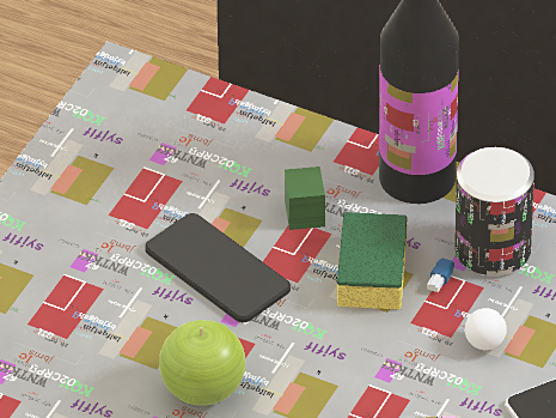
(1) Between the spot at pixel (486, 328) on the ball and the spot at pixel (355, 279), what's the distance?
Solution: 0.14 metres.
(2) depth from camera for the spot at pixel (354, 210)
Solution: 4.84 metres.
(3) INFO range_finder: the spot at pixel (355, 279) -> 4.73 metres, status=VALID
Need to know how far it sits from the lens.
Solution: 4.73 metres.
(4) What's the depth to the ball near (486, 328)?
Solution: 4.68 metres.
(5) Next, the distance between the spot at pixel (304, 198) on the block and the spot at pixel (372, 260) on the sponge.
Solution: 0.1 metres.
